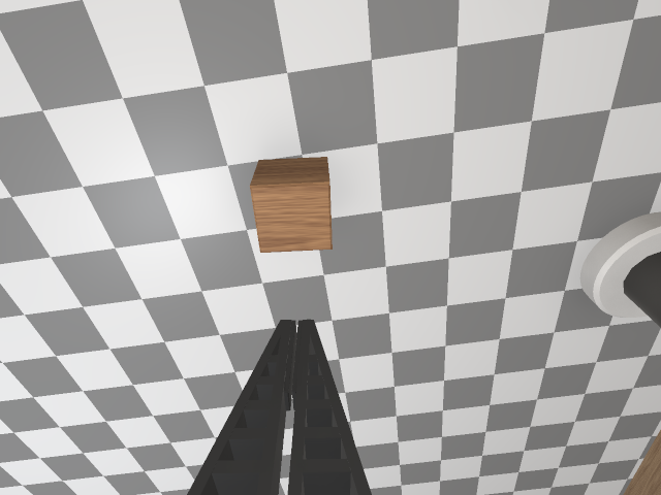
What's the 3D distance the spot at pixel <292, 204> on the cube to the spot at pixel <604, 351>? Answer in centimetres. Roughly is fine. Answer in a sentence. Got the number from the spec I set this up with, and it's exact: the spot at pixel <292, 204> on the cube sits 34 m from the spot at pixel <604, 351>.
Roughly 34 cm. The 34 m figure must have the wrong number or unit.

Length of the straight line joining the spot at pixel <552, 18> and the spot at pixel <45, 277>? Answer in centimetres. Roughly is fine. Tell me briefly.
Close to 38 cm.

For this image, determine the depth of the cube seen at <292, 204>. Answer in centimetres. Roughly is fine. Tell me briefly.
About 22 cm from the camera.

